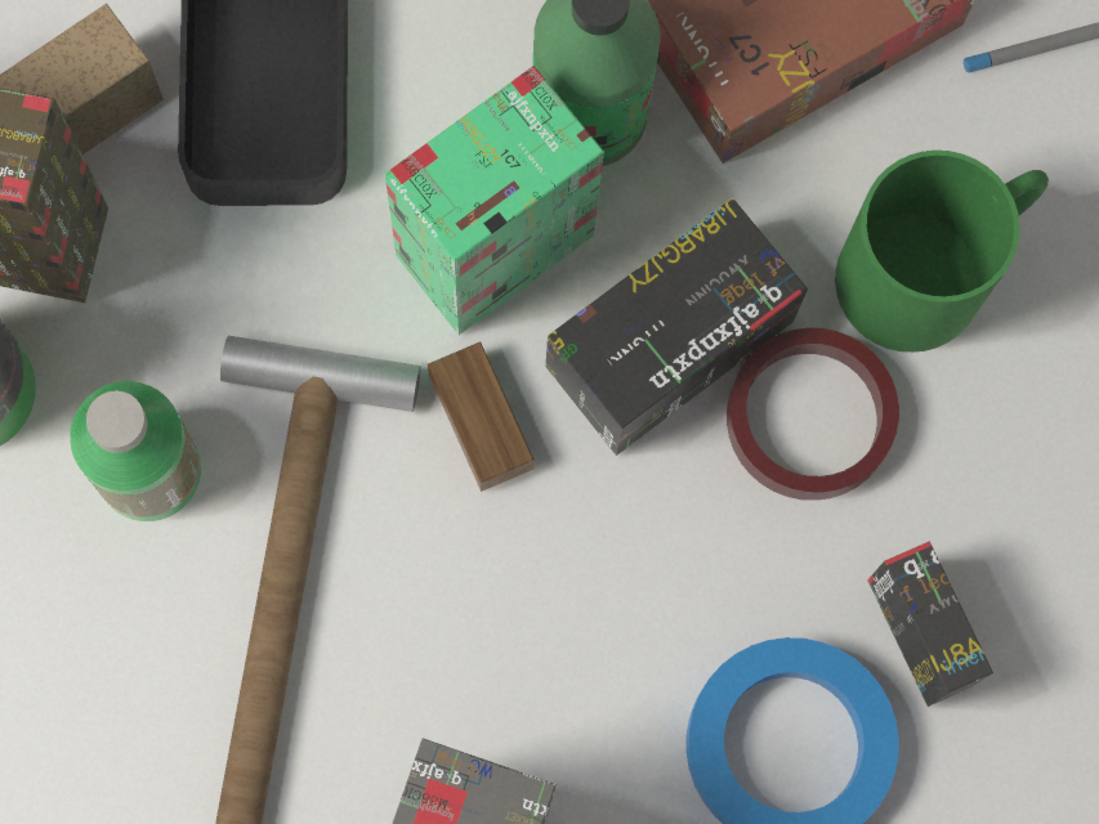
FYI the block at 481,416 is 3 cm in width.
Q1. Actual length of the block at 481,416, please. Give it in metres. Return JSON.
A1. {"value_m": 0.07}

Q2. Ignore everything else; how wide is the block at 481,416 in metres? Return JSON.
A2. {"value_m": 0.03}

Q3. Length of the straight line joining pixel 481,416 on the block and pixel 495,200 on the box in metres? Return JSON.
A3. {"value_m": 0.14}

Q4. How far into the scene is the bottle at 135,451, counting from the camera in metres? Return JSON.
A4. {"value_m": 1.24}

